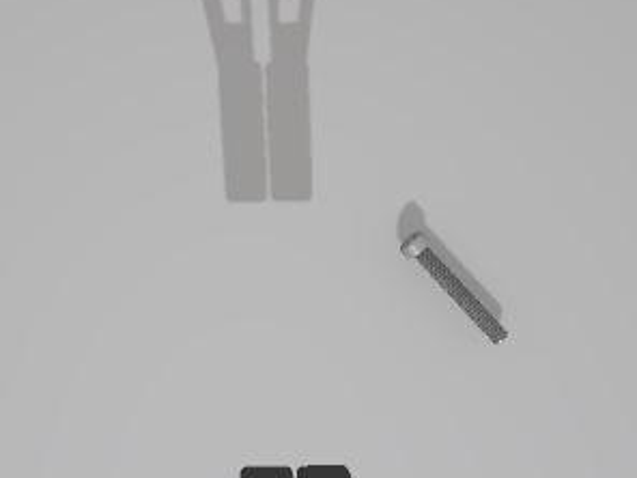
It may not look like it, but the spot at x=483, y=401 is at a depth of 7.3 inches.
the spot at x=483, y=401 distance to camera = 7.3 inches
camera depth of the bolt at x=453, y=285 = 6.9 inches
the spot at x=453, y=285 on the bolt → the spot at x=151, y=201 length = 3.3 inches
